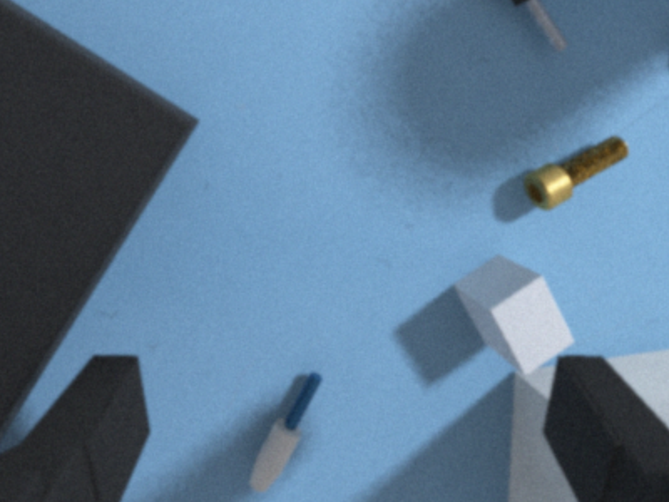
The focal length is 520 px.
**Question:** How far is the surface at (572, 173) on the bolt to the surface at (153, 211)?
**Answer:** 11.7 cm

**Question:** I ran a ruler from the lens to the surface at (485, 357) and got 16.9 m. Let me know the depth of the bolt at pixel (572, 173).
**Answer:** 14.9 cm

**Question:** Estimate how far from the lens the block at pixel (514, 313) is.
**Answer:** 14.1 cm

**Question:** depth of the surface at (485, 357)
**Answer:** Roughly 16.9 cm. The 16.9 m figure must have the wrong number or unit.

